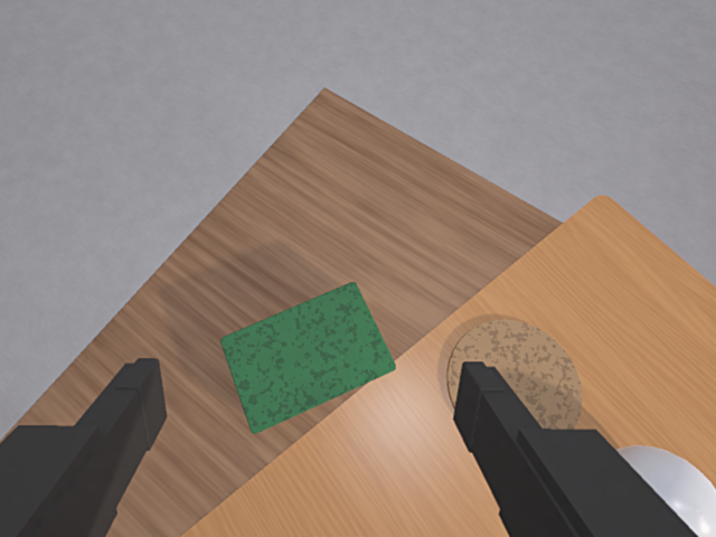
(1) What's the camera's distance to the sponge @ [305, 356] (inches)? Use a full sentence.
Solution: Seen from the camera, the sponge @ [305, 356] lies at a depth of 9.8 inches.
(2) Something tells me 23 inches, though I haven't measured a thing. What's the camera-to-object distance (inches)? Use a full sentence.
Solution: The camera is separated from the sponge @ [305, 356] by 9.8 inches.
